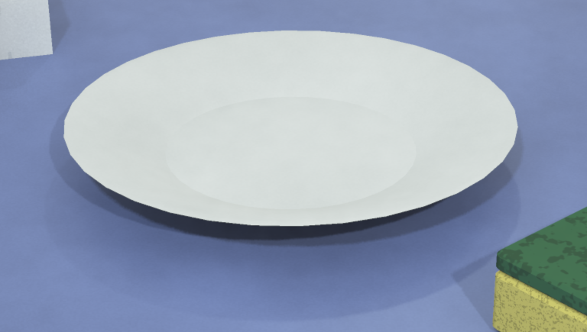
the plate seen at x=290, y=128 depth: 553 millimetres
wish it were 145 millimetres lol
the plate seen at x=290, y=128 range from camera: 553 millimetres
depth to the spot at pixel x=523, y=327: 426 millimetres
